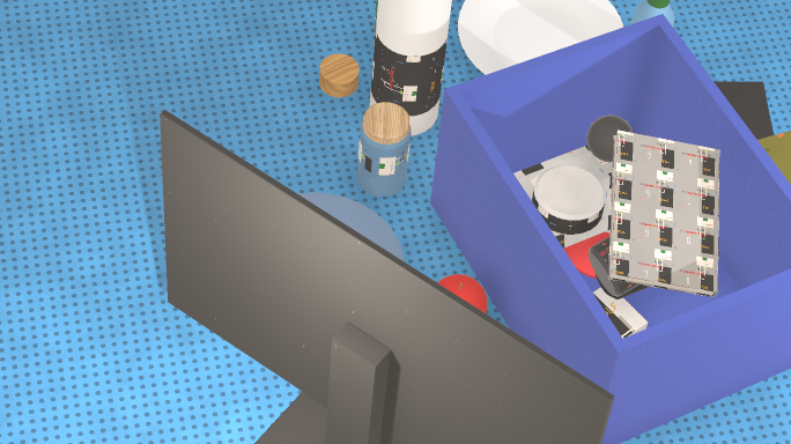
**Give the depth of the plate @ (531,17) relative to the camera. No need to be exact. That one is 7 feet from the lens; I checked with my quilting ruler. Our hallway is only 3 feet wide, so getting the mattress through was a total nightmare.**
7 feet

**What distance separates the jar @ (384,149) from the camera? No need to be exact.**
approximately 6 feet

